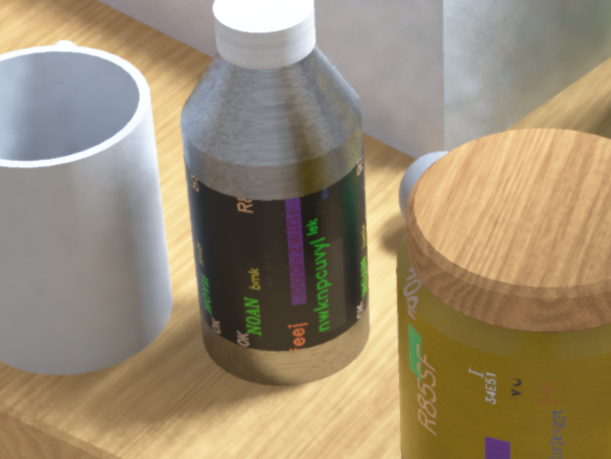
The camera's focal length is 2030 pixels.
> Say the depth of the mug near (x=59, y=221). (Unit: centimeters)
Somewhere near 63.5 cm.
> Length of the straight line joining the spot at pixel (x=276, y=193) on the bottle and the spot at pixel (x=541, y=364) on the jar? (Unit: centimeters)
Just about 12.7 cm.
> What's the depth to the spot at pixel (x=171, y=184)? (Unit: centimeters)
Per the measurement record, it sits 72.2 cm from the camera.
It's 72.2 cm.
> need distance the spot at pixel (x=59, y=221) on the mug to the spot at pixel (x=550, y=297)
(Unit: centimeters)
I get 17.9 cm.
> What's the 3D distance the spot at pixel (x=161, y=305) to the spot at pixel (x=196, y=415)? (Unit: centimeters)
I get 4.5 cm.
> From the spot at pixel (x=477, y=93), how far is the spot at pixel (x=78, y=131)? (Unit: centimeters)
I get 14.5 cm.
